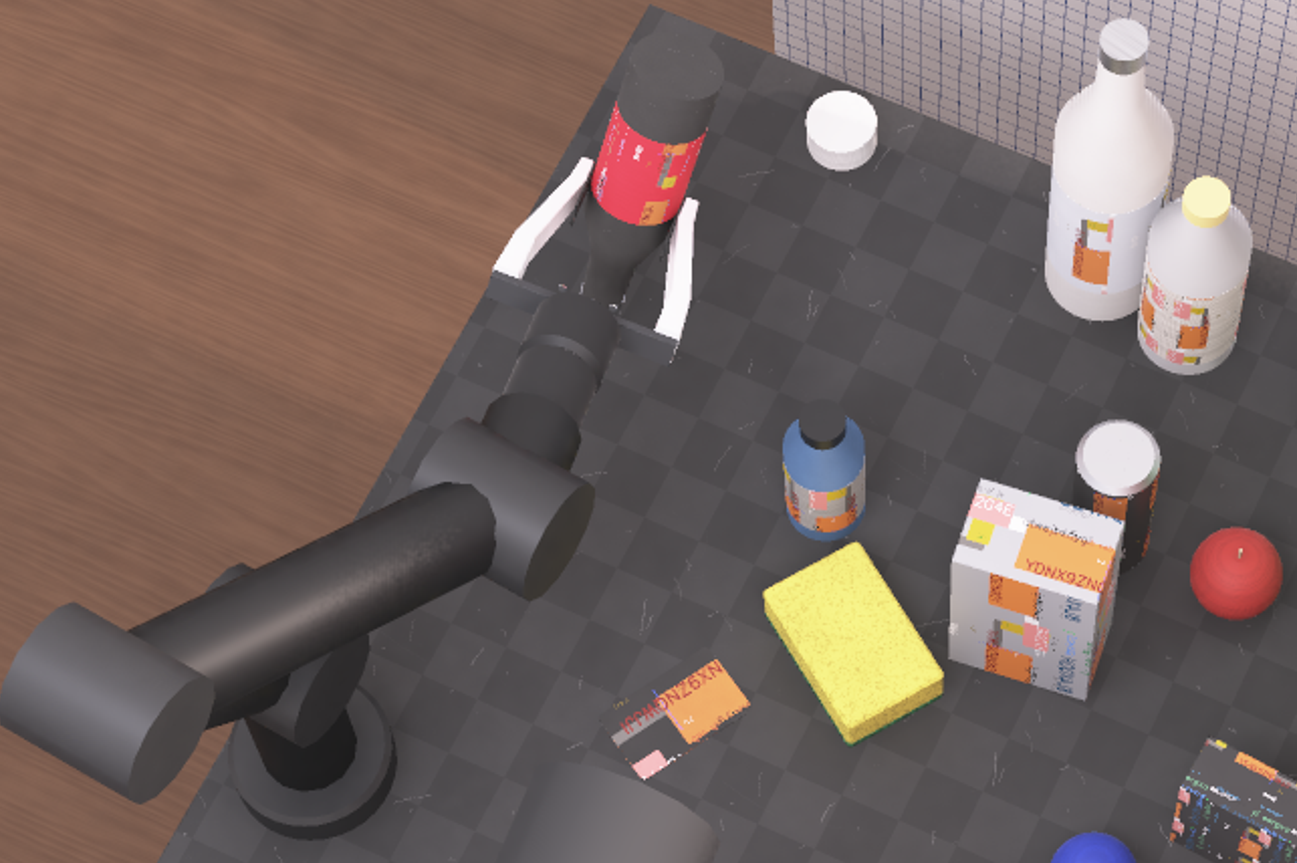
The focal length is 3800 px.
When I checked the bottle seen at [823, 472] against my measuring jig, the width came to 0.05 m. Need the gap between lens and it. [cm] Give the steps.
Actual size ≈ 5.0 cm (given)
Opposite edges: (785, 469), (864, 469)
Size in pixels = 864 - 785 = 79 px
Distance from the camera = focal length × actual size / size in pixels = 3800 × 5.0 / 79 = 240.5 cm
